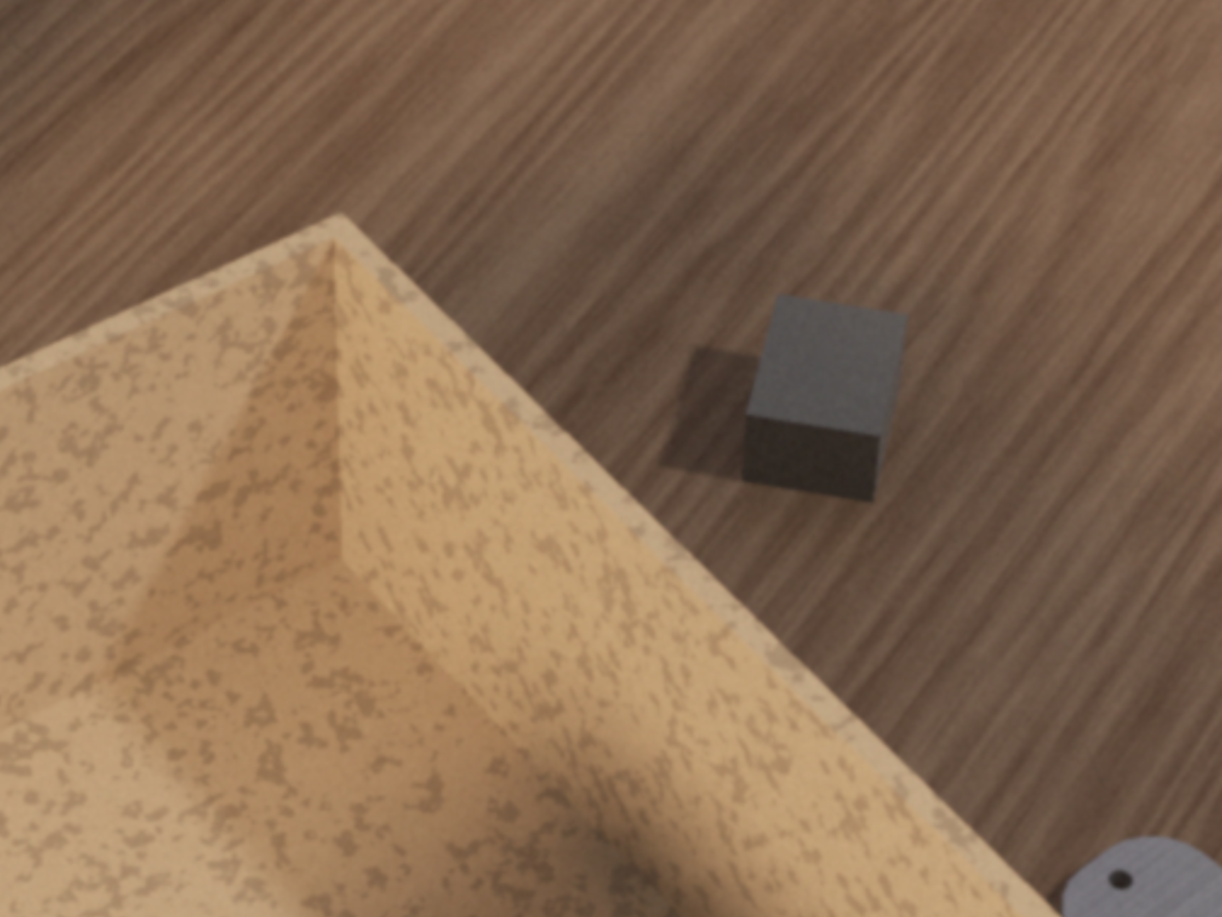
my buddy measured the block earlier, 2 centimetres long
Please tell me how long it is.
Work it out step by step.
True size = 2.0 cm (given)
There's nothing to calculate: the length is 2.0 cm.
